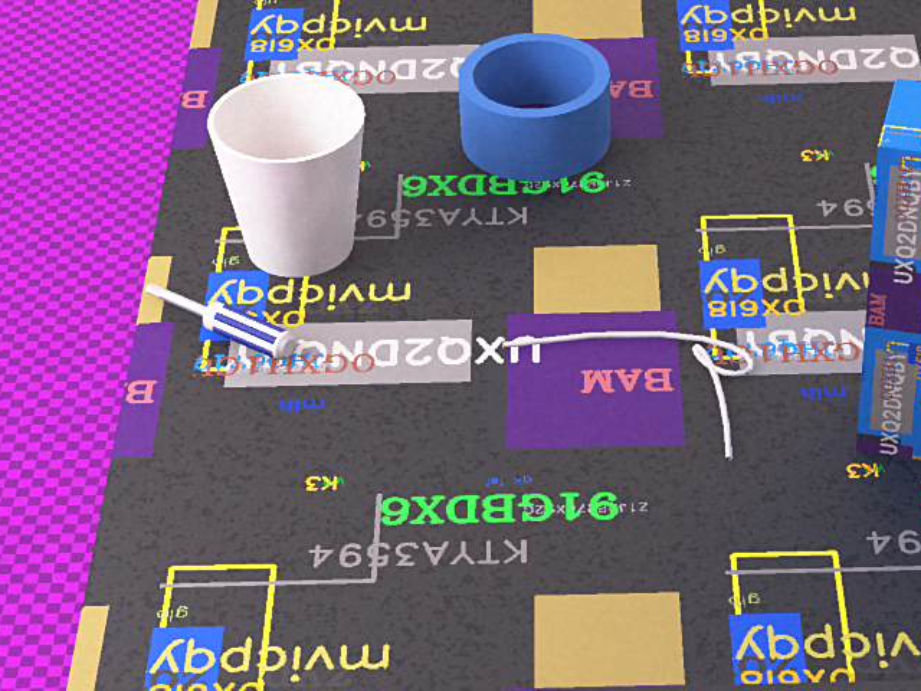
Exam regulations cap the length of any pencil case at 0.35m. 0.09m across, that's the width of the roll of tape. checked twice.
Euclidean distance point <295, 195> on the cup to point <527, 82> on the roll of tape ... 0.23m
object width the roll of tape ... 0.09m
